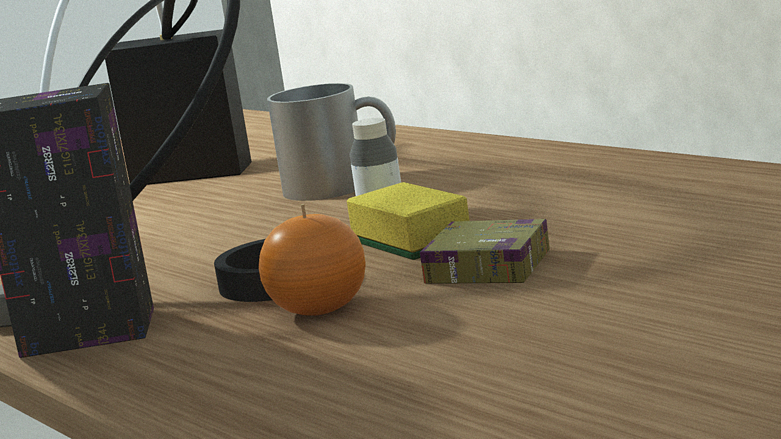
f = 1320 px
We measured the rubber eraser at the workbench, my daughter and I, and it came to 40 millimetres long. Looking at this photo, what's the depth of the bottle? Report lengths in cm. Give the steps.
Actual size ≈ 6.4 cm
Endpoints: (368, 118), (378, 189)
Apparent size = sqrt((378 - 368)^2 + (189 - 118)^2) = 72 px
Depth = focal length * actual size / apparent size = 1320 * 6.4 / 72 = 117.3 cm
